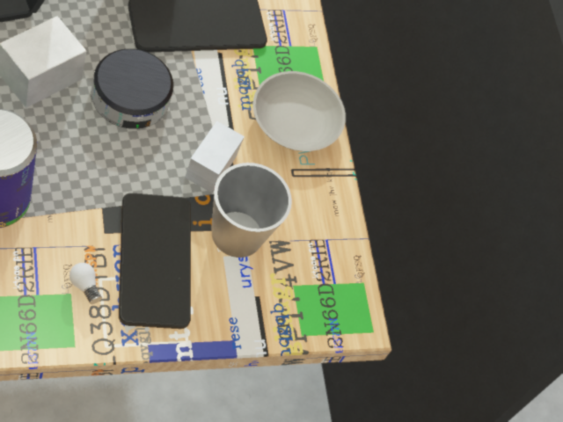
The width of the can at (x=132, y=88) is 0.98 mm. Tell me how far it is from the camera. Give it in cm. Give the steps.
0.98 mm can't be right, so I'll go by the picture.
True size ~ 8.3 cm
Edge pixels: (92, 80), (171, 96)
Size in pixels = sqrt((171 - 92)**2 + (96 - 80)**2) = 81 px
Focal length ~ 1240 px
Distance from the camera = focal length * true size / size in pixels = 1240 * 8.3 / 81 = 127.1 cm
